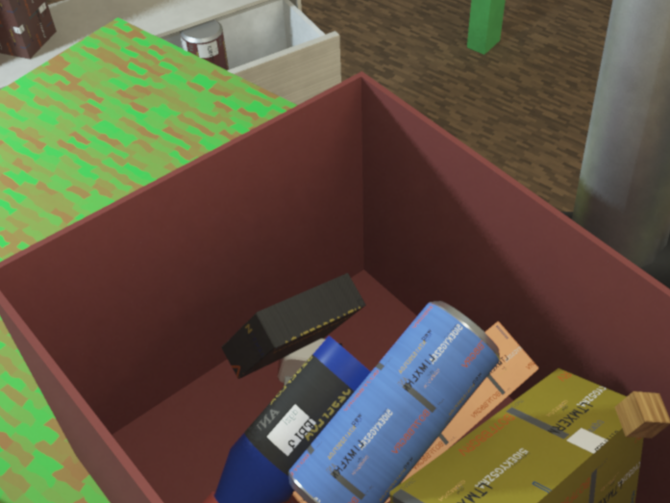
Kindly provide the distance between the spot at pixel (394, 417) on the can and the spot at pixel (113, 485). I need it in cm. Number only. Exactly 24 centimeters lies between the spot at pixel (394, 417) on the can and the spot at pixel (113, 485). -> 24
